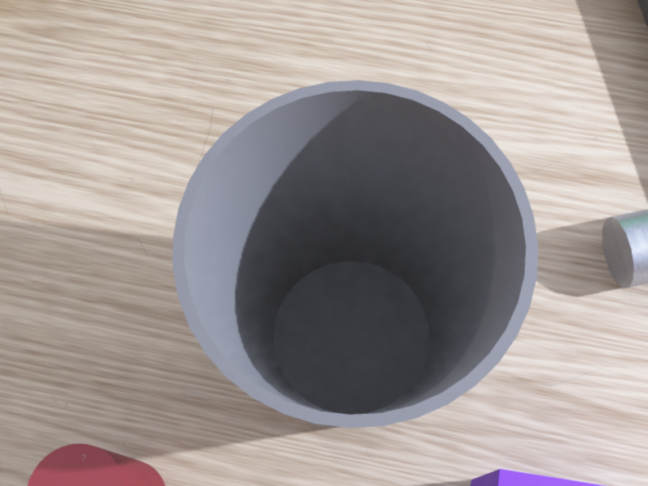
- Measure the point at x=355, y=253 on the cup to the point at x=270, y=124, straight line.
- Somewhere around 9.9 cm.
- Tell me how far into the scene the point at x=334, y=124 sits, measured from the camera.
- The depth is 23.6 cm.
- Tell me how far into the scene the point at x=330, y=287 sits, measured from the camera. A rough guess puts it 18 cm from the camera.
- About 31.7 cm.
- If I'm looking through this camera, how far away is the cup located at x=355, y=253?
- The depth is 31.4 cm.
